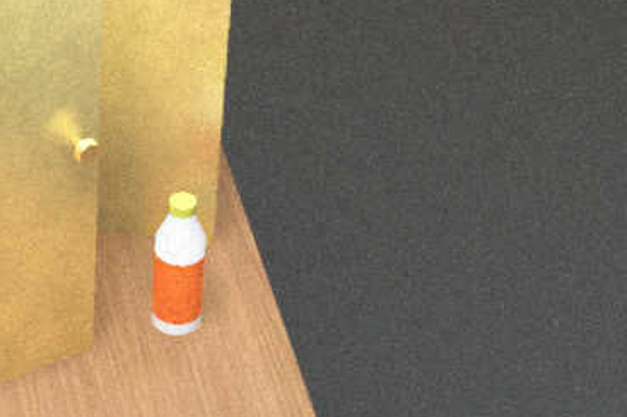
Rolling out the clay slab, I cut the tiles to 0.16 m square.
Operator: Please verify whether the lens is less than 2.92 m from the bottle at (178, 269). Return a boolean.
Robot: True
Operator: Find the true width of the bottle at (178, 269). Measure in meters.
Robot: Measured across, the bottle at (178, 269) comes to 0.06 m.
